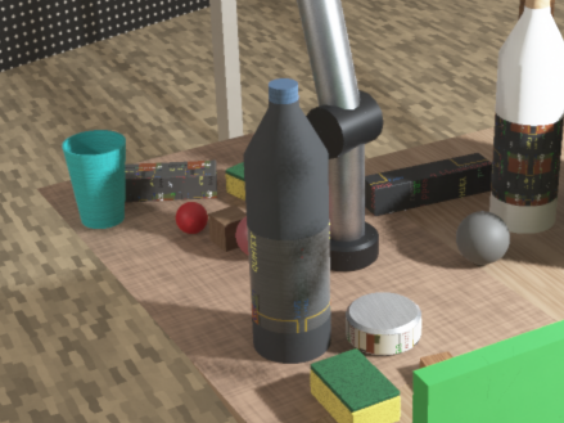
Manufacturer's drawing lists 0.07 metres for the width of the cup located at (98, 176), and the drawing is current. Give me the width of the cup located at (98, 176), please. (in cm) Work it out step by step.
Physical size = 7.0 cm (given)
There's nothing to calculate: the width is 7.0 cm.
